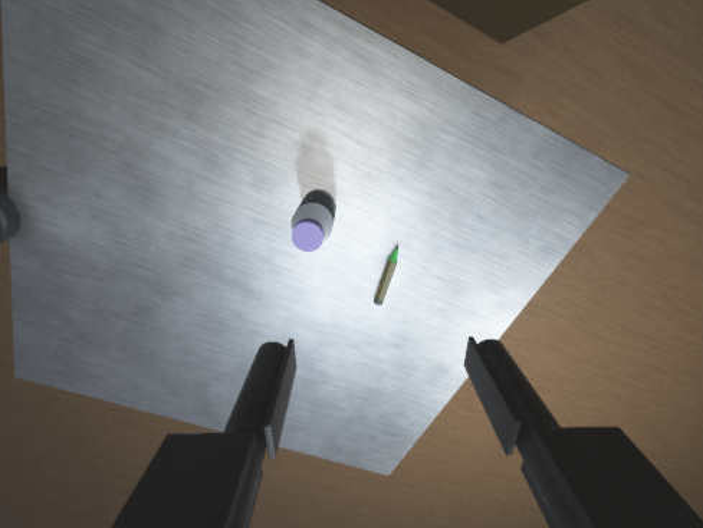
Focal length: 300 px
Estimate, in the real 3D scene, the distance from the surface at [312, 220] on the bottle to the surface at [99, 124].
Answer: 285 mm
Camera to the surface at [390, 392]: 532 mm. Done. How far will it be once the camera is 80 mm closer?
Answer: 452 mm
